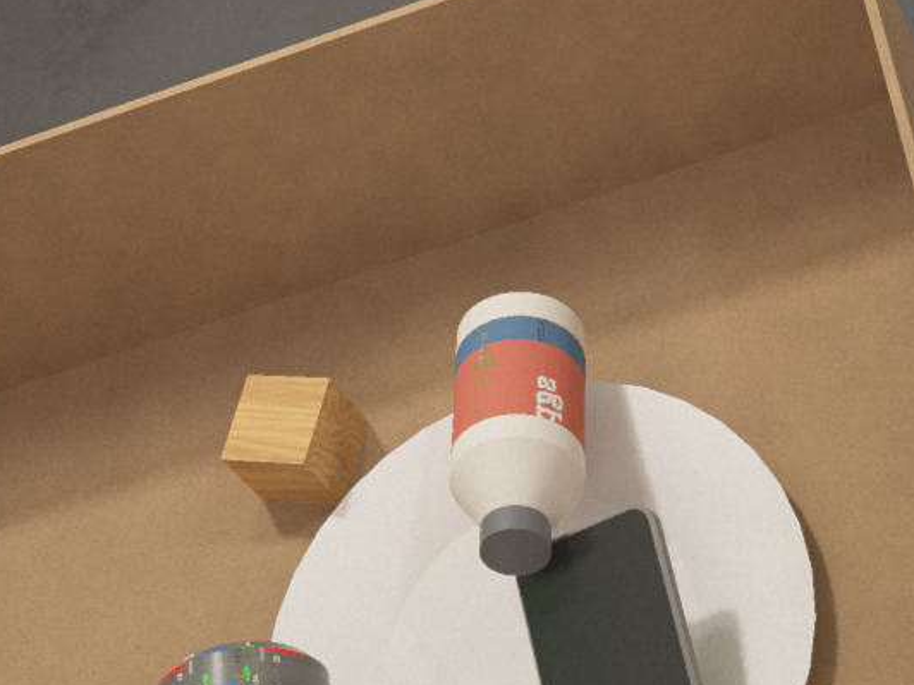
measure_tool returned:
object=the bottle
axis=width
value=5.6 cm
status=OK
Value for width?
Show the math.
Real size ≈ 5.6 cm (your figure)
There's nothing to calculate: the width is 5.6 cm.
